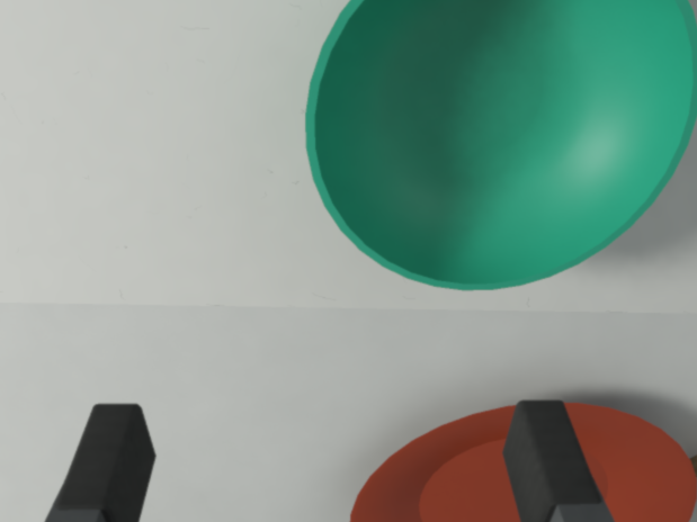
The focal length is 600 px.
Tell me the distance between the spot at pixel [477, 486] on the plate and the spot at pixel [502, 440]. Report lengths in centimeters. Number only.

3.9

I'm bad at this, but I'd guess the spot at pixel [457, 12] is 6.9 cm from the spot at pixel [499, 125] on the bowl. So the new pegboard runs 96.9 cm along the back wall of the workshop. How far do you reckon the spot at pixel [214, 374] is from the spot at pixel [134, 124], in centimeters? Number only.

12.9

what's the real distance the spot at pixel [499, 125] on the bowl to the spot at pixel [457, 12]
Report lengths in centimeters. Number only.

4.5

